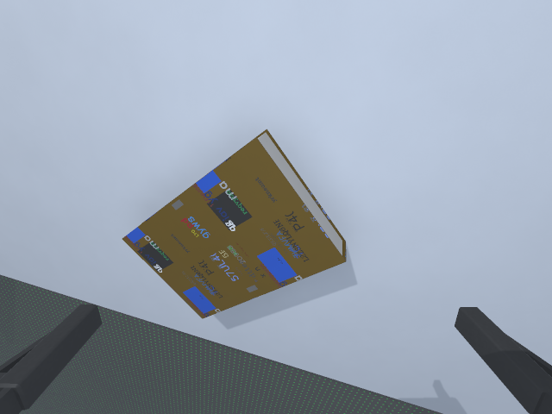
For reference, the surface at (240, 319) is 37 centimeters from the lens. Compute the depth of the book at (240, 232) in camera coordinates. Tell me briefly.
The distance from the camera to the book at (240, 232) is 25.4 centimeters.
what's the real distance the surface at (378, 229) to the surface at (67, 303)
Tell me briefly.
Straight-line distance, the surface at (378, 229) to the surface at (67, 303): 267.8 centimeters.
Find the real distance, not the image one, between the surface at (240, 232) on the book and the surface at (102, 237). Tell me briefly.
The surface at (240, 232) on the book and the surface at (102, 237) are 22.5 centimeters apart.
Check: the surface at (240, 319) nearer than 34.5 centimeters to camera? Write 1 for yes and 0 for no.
0
